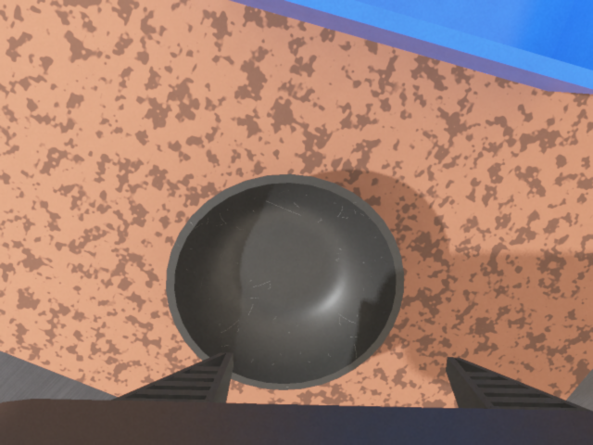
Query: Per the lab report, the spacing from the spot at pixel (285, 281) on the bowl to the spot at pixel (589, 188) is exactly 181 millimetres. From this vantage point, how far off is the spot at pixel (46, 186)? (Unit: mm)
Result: 246 millimetres
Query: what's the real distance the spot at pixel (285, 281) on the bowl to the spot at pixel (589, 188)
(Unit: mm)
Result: 181 millimetres
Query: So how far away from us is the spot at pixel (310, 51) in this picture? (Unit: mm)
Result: 229 millimetres
